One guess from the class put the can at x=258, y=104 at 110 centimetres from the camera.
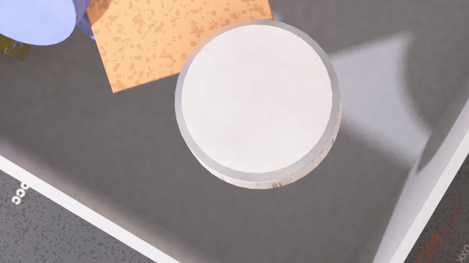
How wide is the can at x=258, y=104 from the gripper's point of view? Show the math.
Distance from the camera ≈ 93.4 cm
Opposite edges: (176, 116), (339, 91)
Apparent size = √((339 − 176)² + (116 − 91)²) = 165 px
Focal length ≈ 1830 px
Real size = distance from the camera × apparent size ÷ focal length = 93.4 × 165 ÷ 1830 = 8.4 cm
